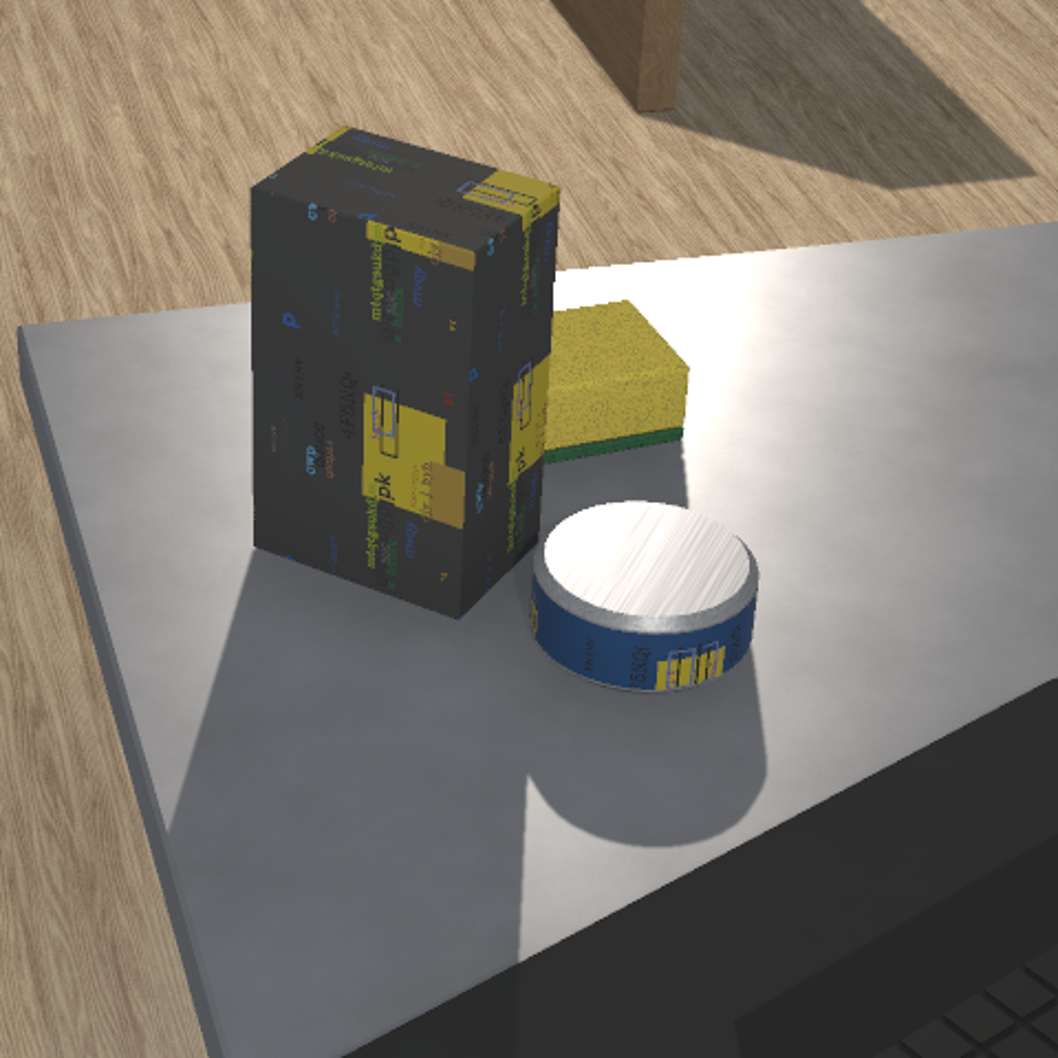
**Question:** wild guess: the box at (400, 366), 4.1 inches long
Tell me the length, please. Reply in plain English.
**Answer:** It measures roughly 6.8 inches.

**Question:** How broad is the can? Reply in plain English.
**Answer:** Around 3.2 inches, I'd say.

